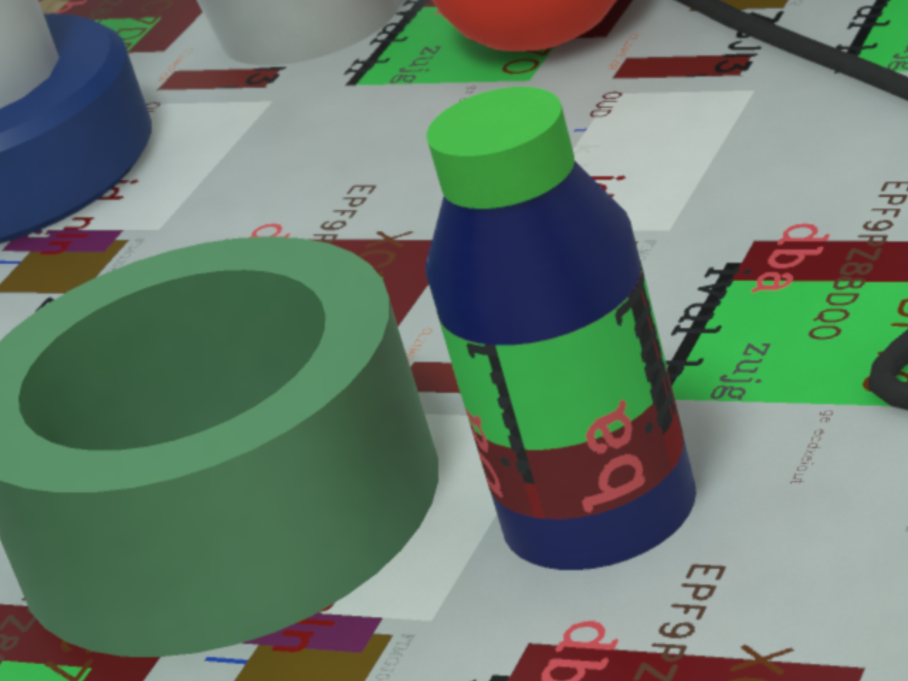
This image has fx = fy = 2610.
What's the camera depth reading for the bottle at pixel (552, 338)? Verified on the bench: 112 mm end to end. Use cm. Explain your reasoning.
Actual span: about 11.2 cm, as given
Edge pixels: (487, 91), (610, 565)
Span in pixels = sqrt((610 - 487)^2 + (565 - 91)^2) = 490 px
Distance from the camera = focal length * actual span / span in pixels = 2610 * 11.2 / 490 = 59.7 cm
